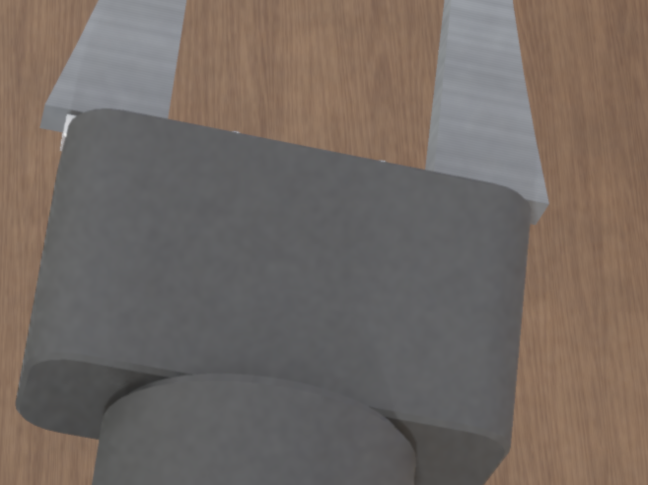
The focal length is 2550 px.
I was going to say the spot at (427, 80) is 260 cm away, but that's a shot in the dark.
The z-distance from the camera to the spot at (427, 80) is 187.9 cm.
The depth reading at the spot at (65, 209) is 55.5 cm.
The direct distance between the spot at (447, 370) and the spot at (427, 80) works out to 133.6 cm.
